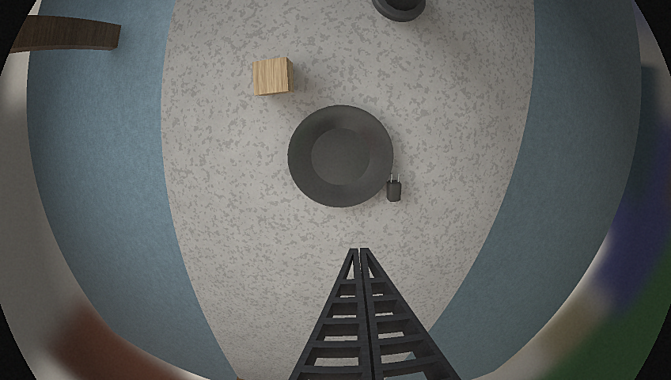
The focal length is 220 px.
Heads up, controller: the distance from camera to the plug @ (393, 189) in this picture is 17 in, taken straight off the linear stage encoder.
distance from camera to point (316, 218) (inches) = 19.2
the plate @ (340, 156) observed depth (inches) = 16.9
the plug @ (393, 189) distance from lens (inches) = 17
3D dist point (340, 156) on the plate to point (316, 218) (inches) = 5.9
